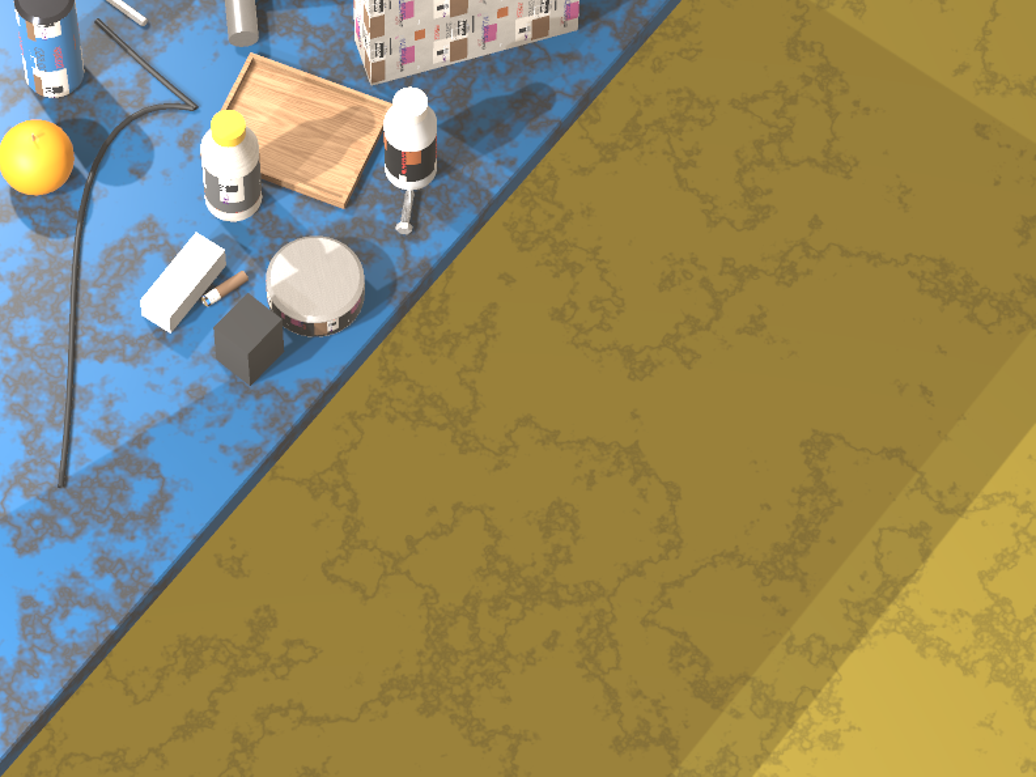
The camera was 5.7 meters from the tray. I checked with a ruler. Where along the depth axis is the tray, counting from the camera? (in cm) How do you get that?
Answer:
Distance from the camera = 570.0 cm, as given
Answer: 570.0 cm
